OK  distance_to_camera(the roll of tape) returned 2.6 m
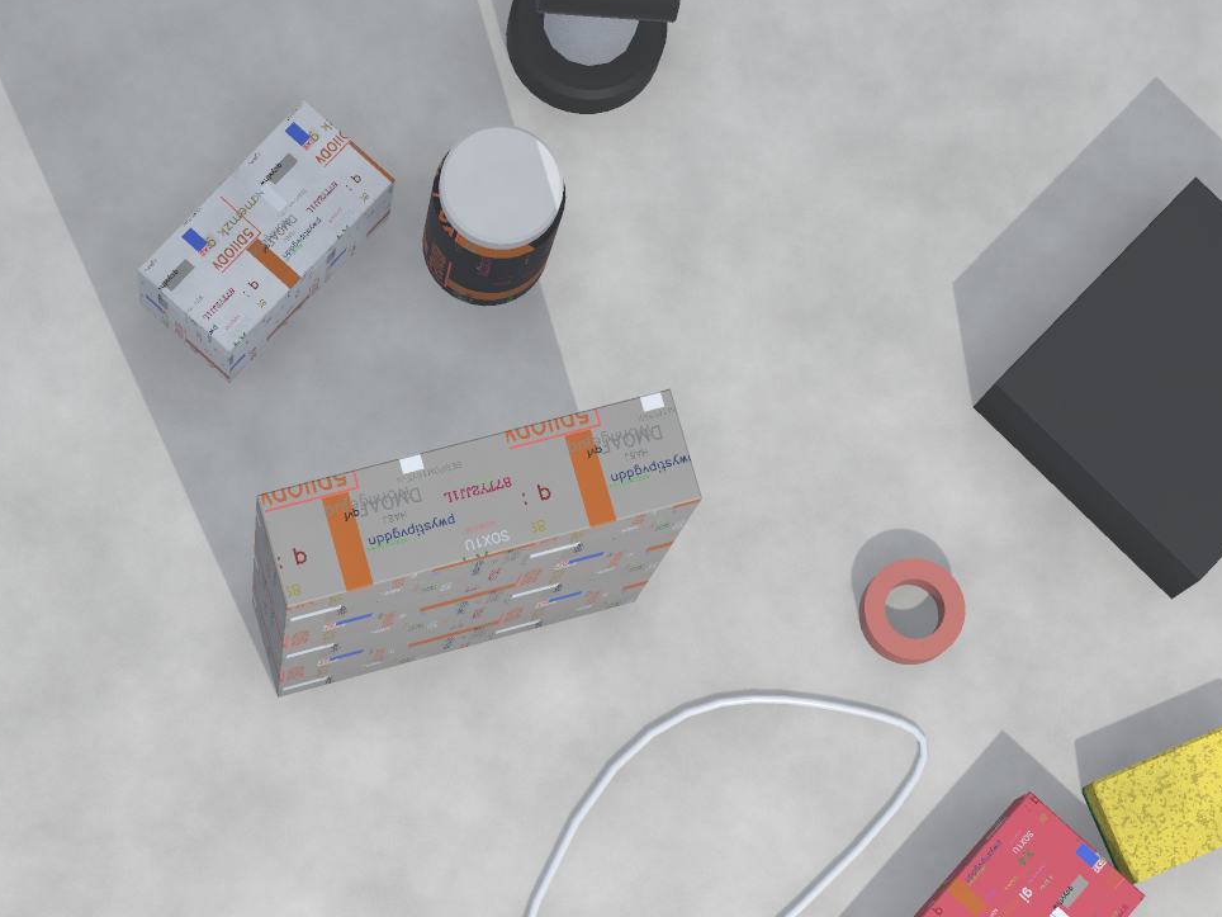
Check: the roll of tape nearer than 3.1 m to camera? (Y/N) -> Y
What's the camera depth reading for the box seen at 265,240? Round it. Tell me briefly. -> The camera is separated from the box seen at 265,240 by 2.5 m.
